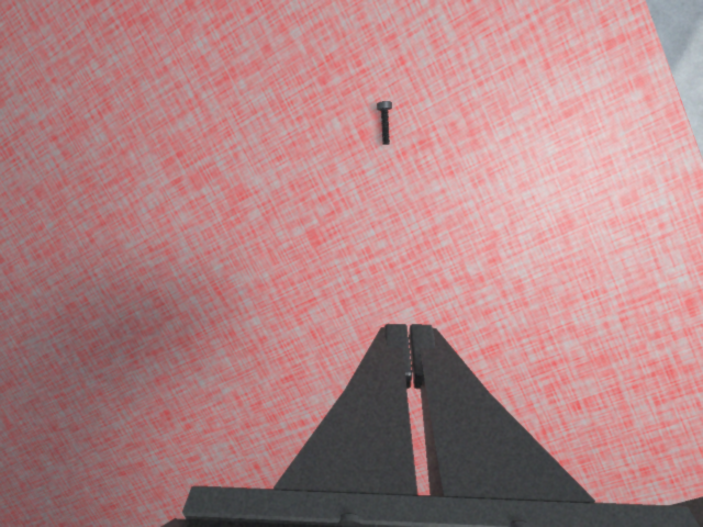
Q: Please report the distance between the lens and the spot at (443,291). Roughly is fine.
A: Approximately 42 centimeters.
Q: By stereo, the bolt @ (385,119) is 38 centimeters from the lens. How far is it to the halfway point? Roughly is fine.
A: It works out to 19 centimeters.
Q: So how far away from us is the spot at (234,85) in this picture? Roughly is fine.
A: 40 centimeters.
